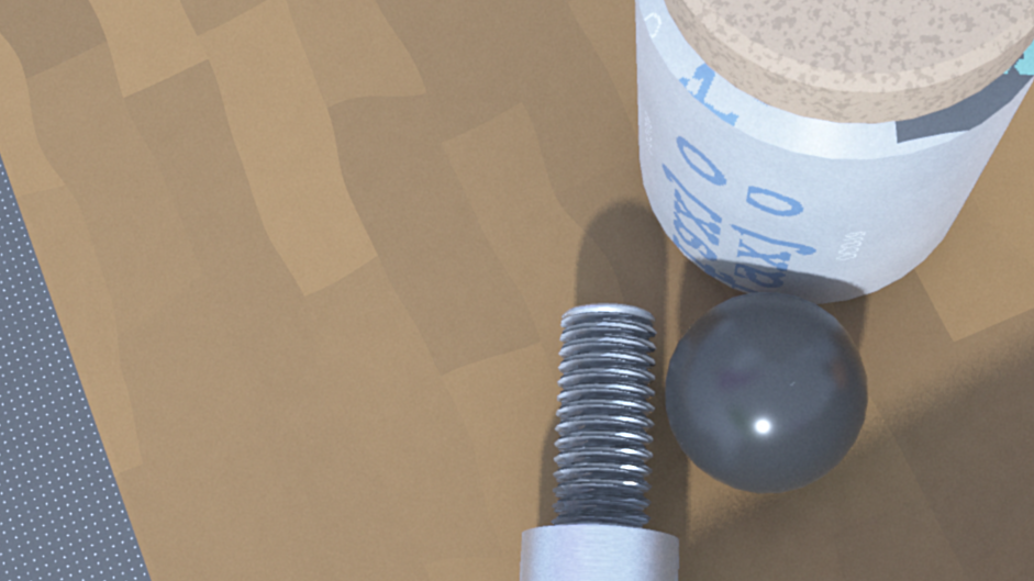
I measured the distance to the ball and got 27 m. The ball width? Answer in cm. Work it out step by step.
27 m can't be right, so I'll go by the picture.
Distance from the camera ≈ 27.2 cm
Endpoints: (665, 392), (867, 392)
Span in pixels = 867 - 665 = 202 px
Focal length ≈ 1420 px
Real span = distance from the camera × span in pixels / focal length = 27.2 × 202 / 1420 = 3.9 cm
